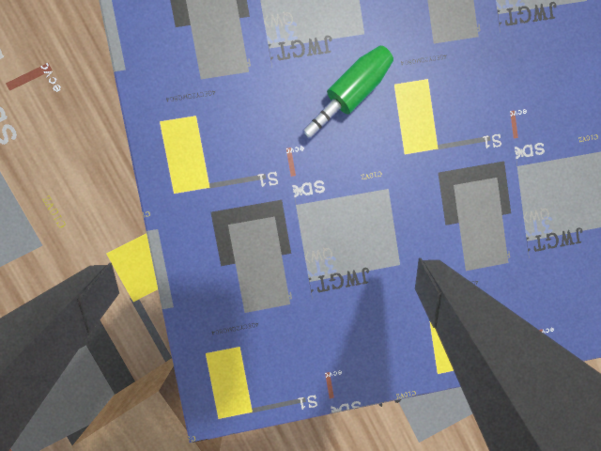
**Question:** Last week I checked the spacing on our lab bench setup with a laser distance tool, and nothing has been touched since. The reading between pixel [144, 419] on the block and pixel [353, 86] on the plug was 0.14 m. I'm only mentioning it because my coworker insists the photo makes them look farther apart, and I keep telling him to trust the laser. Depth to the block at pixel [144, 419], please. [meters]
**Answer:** 0.146

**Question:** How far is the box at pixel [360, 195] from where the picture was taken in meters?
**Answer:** 0.123

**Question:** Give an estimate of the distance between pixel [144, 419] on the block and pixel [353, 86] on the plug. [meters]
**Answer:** 0.14

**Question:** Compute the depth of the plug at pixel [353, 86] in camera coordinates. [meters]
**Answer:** 0.111

